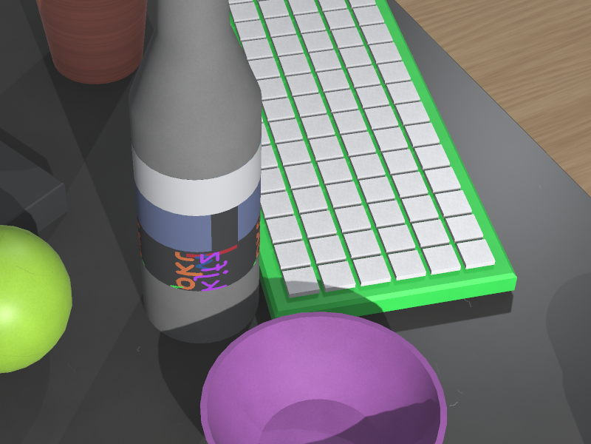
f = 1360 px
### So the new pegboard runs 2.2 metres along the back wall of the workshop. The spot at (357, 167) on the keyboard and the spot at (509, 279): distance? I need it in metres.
Approximately 0.109 metres.

